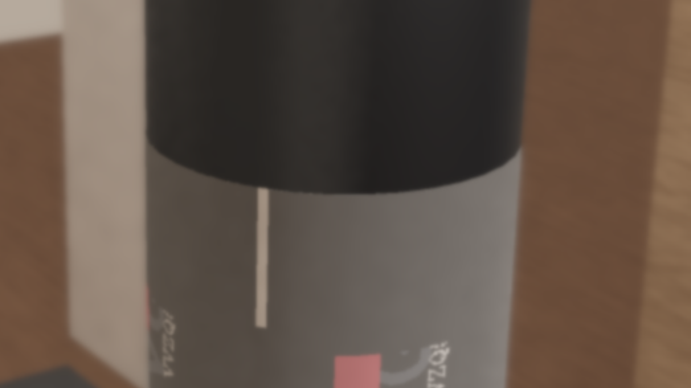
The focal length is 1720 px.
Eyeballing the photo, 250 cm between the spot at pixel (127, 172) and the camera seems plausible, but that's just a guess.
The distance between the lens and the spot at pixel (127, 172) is 302.1 cm.
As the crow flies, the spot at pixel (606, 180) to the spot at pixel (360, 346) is 400.2 cm.
